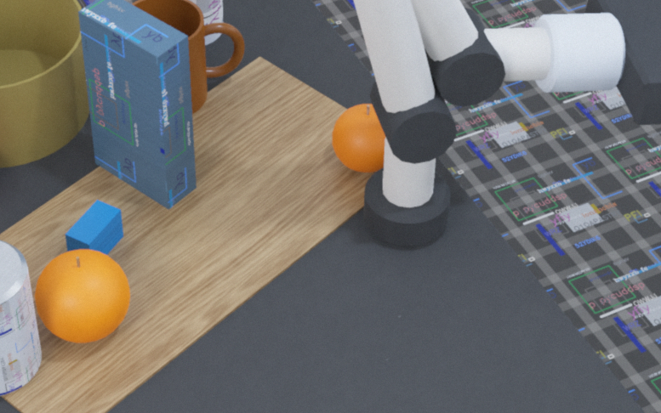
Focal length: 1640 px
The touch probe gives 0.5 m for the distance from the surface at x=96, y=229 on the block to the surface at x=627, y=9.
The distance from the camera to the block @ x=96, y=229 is 1.4 m.
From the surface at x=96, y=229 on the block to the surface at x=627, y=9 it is 0.5 m.
